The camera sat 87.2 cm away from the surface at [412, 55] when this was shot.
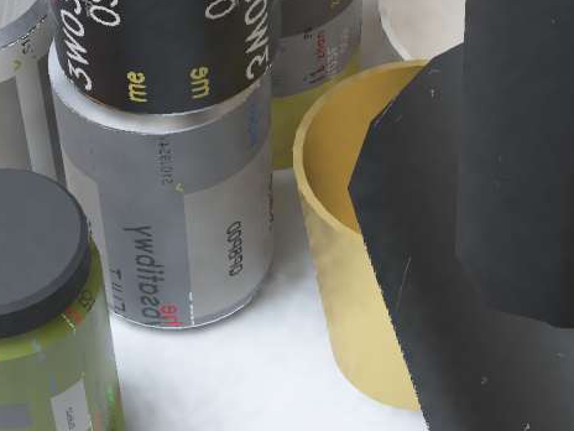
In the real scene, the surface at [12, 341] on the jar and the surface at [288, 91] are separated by 24.6 cm, point to point.
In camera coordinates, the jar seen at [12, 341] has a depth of 61.7 cm.
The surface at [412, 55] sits 87.2 cm from the camera.
